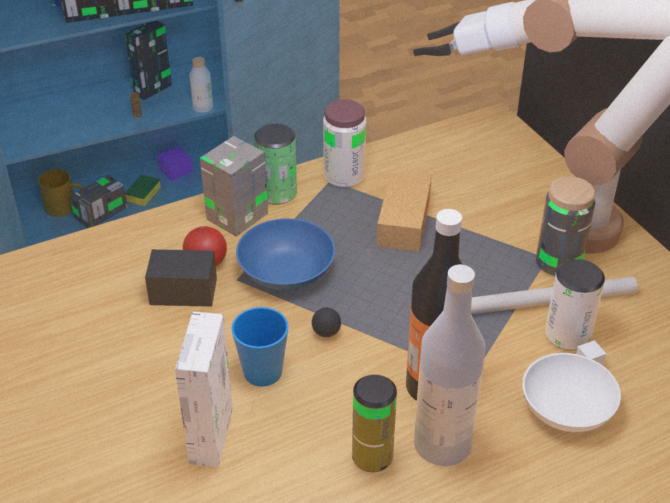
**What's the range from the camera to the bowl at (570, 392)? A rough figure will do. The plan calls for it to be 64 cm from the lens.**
144 cm.

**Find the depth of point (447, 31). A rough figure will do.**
171 cm.

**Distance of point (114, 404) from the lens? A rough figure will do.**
143 cm.

